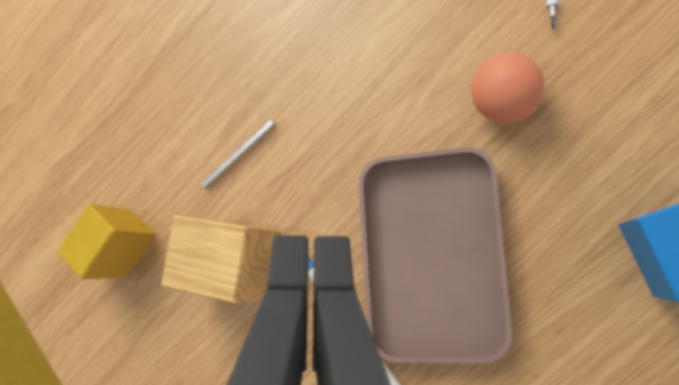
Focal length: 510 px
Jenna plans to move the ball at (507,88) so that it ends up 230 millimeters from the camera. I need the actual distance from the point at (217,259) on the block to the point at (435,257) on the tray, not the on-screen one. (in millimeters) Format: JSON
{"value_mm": 132}

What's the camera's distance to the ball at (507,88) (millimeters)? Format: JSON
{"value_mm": 285}

